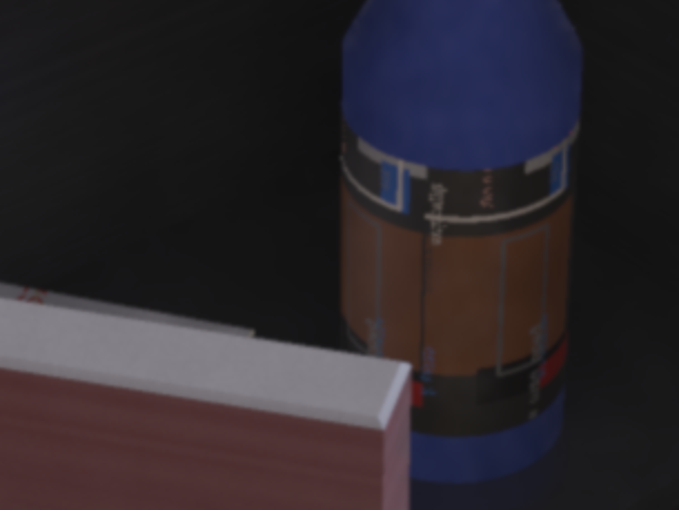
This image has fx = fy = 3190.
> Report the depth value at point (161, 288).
90.1 cm
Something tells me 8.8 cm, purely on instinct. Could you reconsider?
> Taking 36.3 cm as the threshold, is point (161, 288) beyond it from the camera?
yes
